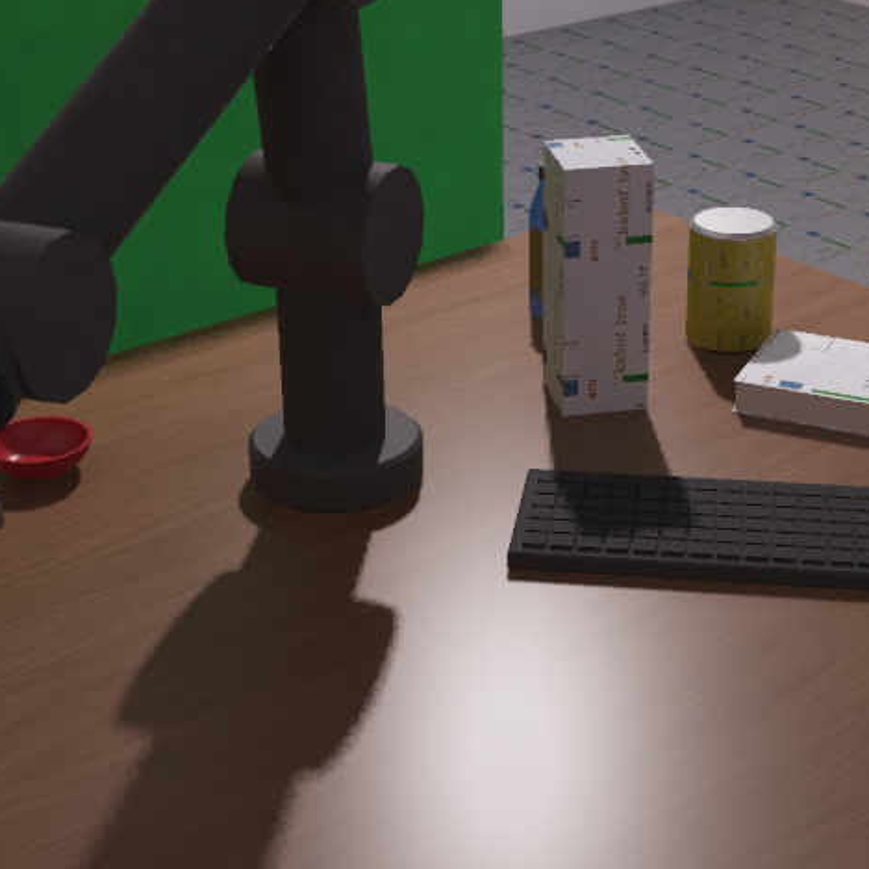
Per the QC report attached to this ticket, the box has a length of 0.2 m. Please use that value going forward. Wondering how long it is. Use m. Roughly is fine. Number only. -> 0.2
